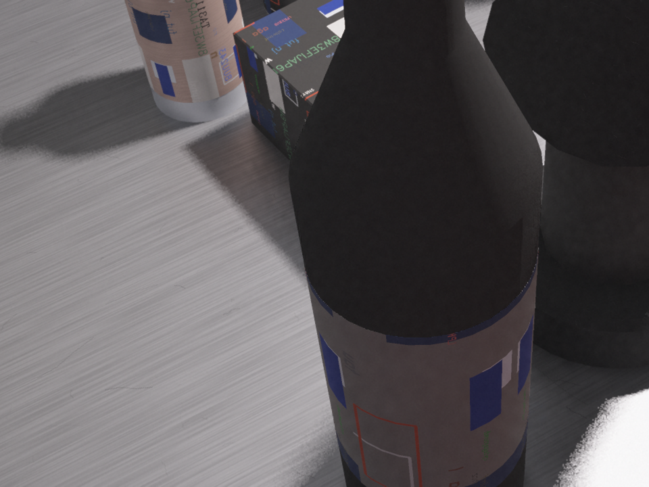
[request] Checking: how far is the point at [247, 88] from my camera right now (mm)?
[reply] Looks like 599 mm.
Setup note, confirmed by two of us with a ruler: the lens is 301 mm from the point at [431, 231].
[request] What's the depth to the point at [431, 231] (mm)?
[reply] 301 mm.
